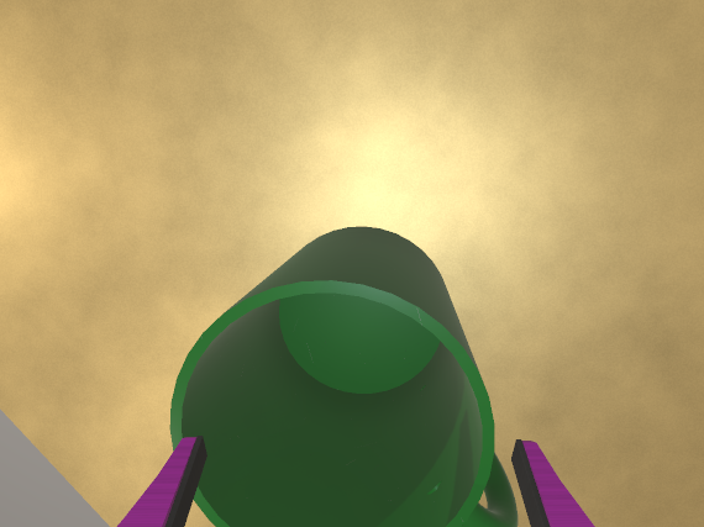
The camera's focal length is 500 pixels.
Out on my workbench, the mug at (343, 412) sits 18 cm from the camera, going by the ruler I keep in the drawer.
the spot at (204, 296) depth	19.8 cm.
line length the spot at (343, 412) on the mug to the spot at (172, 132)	12.1 cm.
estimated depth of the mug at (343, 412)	18 cm.
